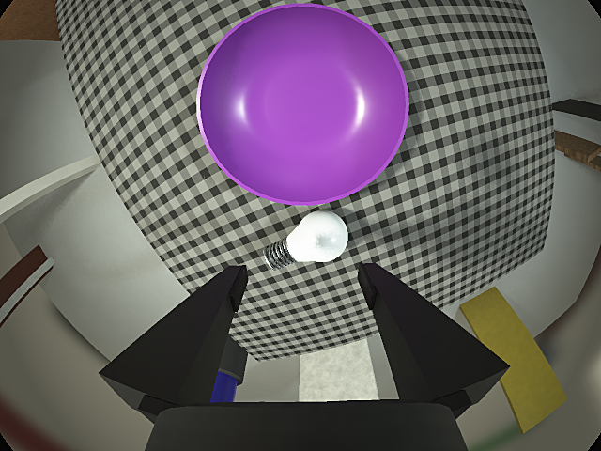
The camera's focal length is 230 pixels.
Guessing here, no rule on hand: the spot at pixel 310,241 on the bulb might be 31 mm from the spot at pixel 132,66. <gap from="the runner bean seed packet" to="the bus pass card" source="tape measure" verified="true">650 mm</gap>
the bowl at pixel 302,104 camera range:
170 mm
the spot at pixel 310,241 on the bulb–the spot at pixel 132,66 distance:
253 mm
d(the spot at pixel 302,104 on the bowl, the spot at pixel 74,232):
2289 mm
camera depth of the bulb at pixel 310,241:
185 mm
